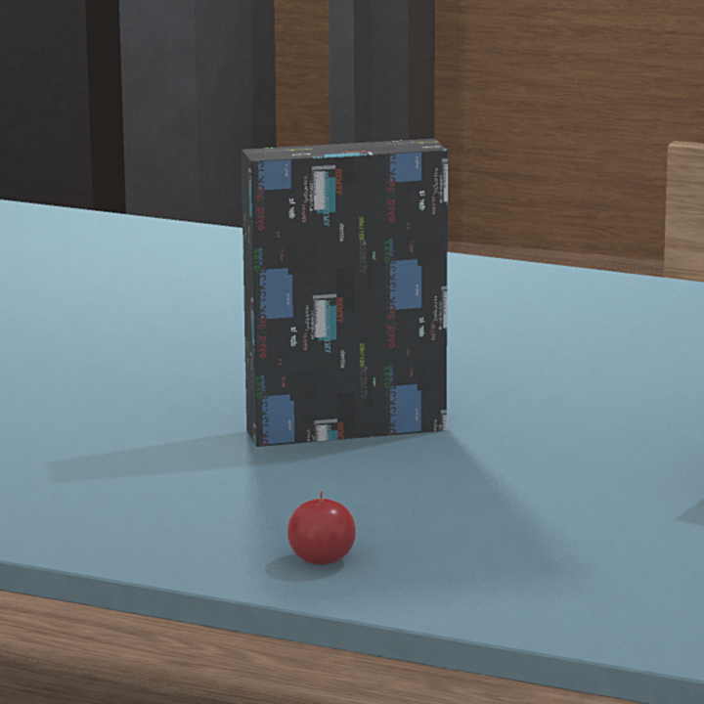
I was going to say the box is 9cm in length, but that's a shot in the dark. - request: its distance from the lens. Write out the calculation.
Actual size ≈ 30.6 cm
Edge pixels: (344, 143), (349, 438)
Size in the image = √((349 - 344)² + (438 - 143)²) = 295 px
Focal length ≈ 2710 px
Distance = focal length × actual size / size in the image = 2710 × 30.6 / 295 = 281.1 cm
